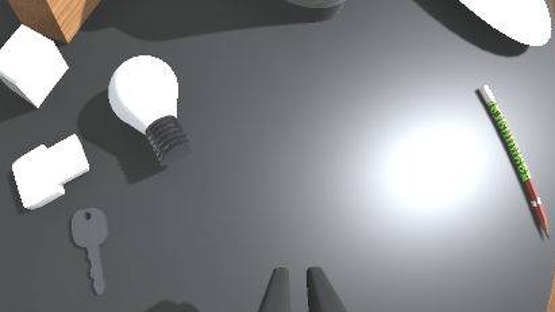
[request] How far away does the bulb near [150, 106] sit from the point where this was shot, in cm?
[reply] 14 centimeters
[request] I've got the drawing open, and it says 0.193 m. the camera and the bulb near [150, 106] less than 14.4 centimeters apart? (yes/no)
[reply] no
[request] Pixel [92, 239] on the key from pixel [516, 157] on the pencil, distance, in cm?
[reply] 38.8 centimeters
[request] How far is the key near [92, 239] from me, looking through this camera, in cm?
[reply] 19.3 centimeters
